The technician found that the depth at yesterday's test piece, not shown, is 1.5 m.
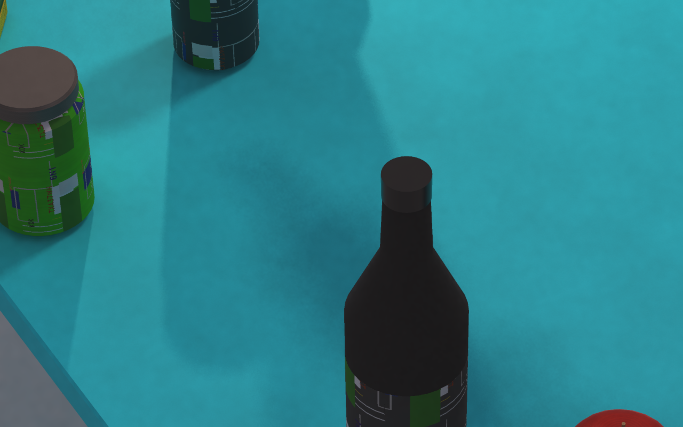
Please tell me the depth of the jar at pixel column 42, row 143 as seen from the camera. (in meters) 2
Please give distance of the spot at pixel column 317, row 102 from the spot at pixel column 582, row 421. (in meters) 0.4
